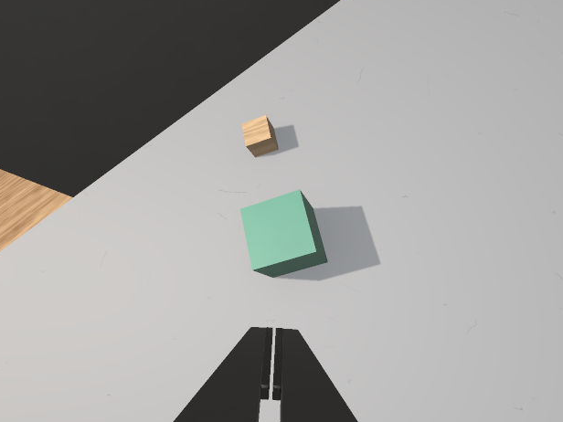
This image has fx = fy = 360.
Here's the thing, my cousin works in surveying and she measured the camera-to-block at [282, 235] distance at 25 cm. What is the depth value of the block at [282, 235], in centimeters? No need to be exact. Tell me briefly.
The camera sees the block at [282, 235] at a depth of 25 cm.

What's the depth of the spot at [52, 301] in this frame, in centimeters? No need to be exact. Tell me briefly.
The camera is separated from the spot at [52, 301] by 35 cm.

